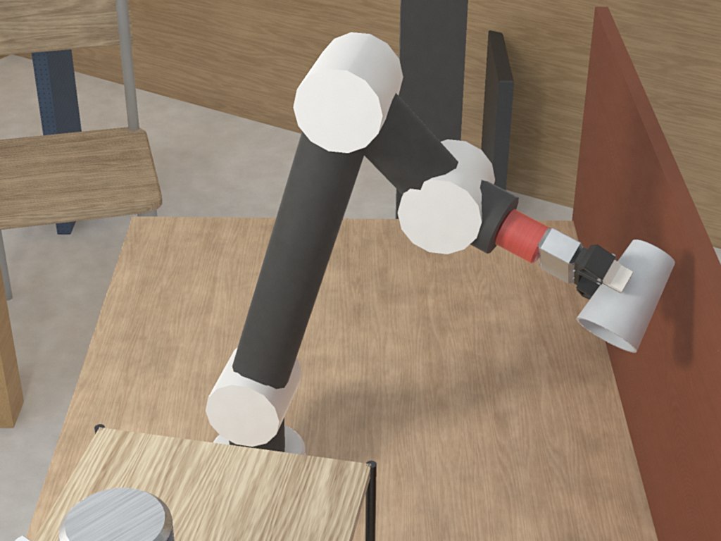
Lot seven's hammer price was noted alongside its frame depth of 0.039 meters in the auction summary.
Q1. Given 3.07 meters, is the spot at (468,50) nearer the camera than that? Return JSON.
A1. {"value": false}

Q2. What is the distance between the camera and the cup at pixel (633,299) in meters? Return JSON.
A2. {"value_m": 1.3}

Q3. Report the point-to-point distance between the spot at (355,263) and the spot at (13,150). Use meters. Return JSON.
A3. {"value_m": 1.43}

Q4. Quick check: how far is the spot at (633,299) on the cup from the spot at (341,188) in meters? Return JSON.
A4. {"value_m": 0.32}

